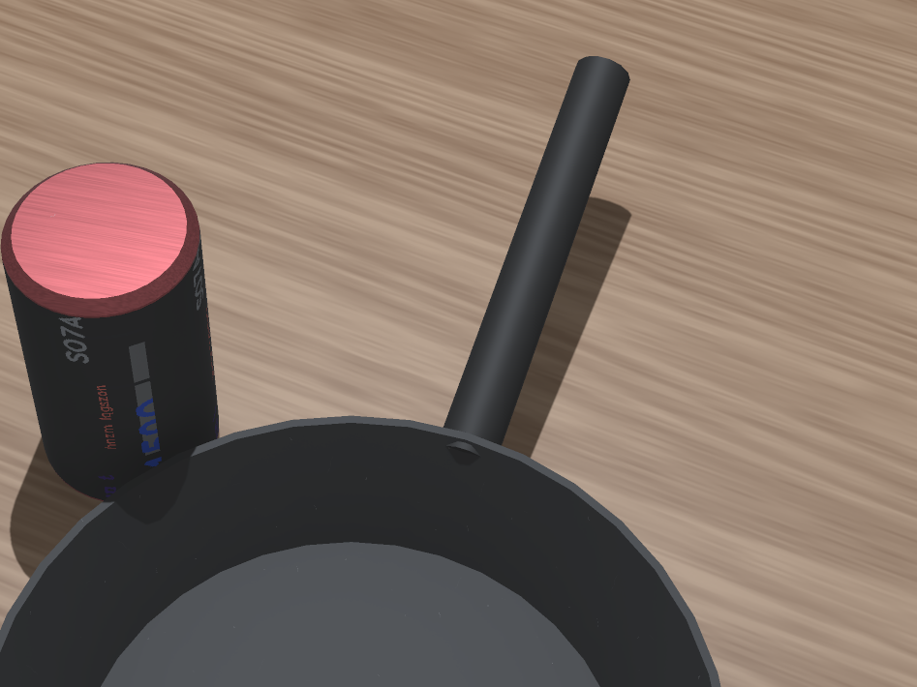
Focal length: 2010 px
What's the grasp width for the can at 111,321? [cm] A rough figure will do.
The width of the can at 111,321 is 6 cm.

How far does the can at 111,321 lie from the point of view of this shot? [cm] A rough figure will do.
In camera coordinates, the can at 111,321 has a depth of 65 cm.

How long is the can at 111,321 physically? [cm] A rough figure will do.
The longest visible dimension of the can at 111,321 is 11 cm.

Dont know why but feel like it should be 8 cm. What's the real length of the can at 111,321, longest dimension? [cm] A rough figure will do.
Along its longest axis, the can at 111,321 measures 11 cm.

